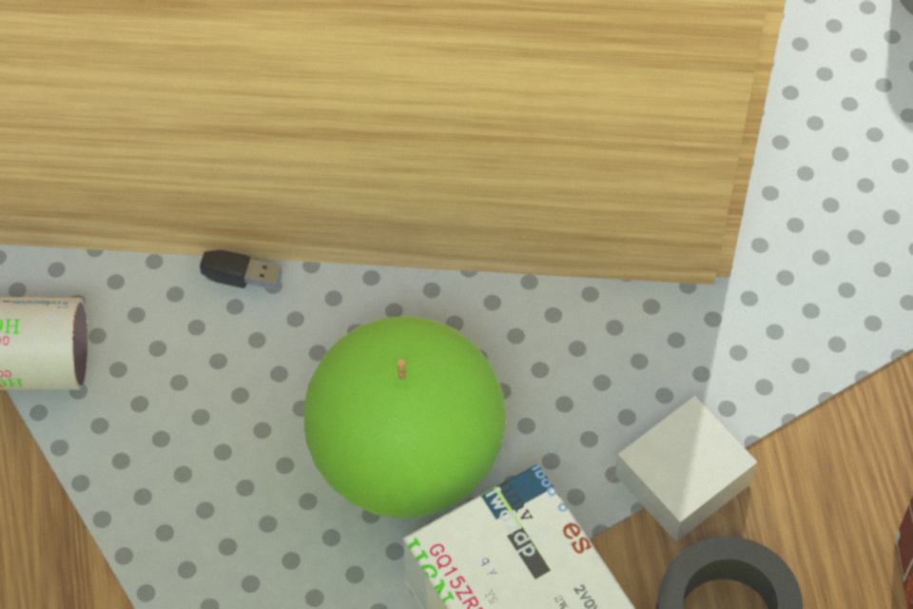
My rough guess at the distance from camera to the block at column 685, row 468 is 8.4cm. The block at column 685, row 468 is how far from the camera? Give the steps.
Real span ≈ 4.0 cm
Endpoints: (641, 503), (730, 433)
Span in pixels = sqrt((730 - 641)^2 + (503 - 433)^2) = 113 px
Focal length ≈ 2390 px
Distance from the camera = focal length * real span / span in pixels = 2390 * 4.0 / 113 = 84.6 cm
